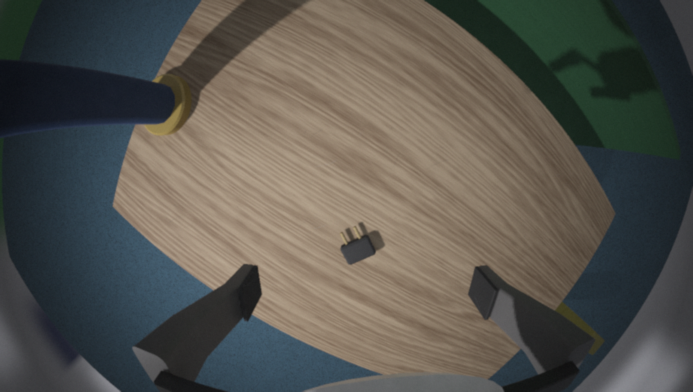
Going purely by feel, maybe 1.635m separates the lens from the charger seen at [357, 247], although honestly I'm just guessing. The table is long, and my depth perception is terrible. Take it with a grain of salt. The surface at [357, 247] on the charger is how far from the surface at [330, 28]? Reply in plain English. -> Between the surface at [357, 247] on the charger and the surface at [330, 28], the distance is 0.287m.
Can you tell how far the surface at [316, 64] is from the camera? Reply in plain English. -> The camera sees the surface at [316, 64] at a depth of 0.292m.
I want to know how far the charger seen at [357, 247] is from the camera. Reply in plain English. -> Seen from the camera, the charger seen at [357, 247] lies at a depth of 0.329m.
